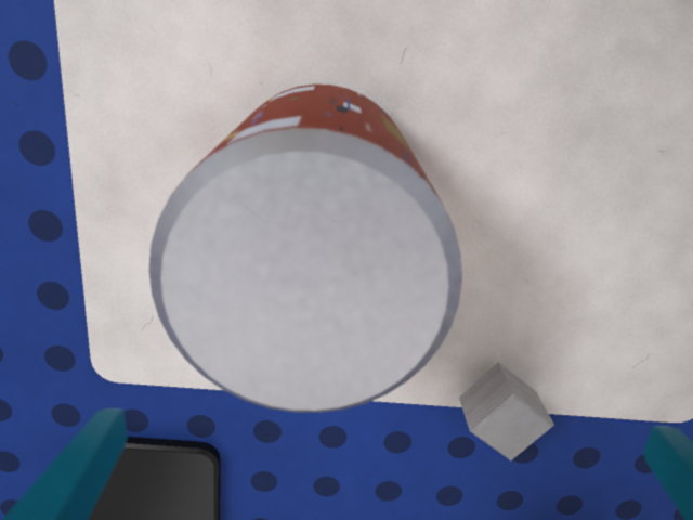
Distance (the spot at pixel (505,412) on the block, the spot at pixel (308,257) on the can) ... 15.9cm.
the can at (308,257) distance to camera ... 12.2cm.
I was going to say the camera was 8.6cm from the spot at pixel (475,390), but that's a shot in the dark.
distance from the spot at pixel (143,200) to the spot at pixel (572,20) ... 18.4cm.
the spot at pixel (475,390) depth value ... 26.3cm.
